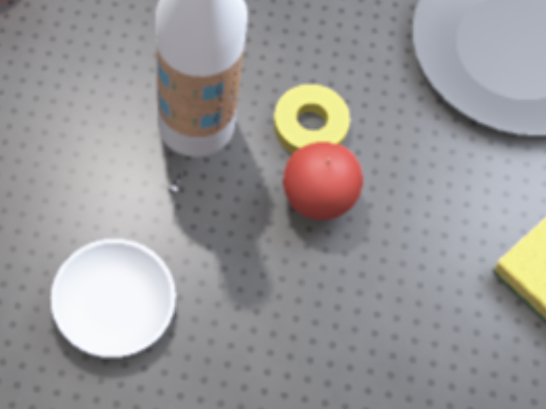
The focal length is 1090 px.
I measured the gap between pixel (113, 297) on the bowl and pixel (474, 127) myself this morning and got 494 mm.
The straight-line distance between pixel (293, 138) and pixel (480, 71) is 264 mm.
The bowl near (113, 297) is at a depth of 1236 mm.
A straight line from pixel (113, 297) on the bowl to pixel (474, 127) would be 494 mm long.
